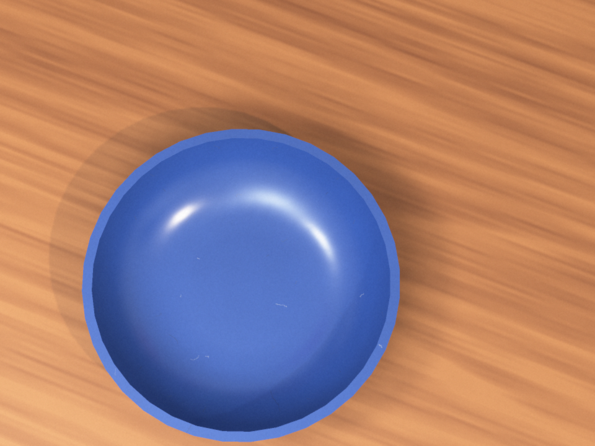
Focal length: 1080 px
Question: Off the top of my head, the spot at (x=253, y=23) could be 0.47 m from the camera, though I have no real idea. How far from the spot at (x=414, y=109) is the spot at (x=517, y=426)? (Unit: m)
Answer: 0.11

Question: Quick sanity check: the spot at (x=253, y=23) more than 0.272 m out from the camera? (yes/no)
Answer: yes

